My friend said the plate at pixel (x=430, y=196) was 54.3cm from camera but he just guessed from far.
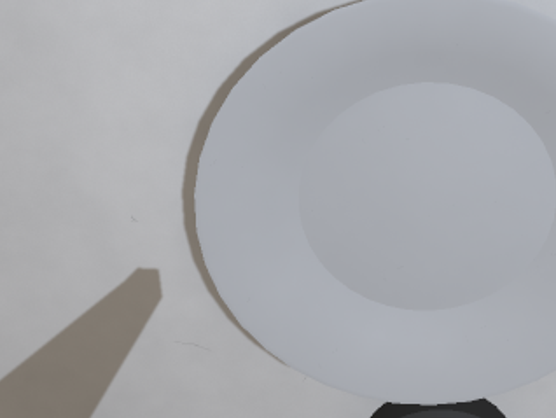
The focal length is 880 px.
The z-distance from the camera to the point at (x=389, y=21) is 36.9cm.
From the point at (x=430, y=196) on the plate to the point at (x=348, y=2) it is 10.2cm.
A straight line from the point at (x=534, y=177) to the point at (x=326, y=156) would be 10.1cm long.
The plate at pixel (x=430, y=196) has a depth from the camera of 42.2cm.
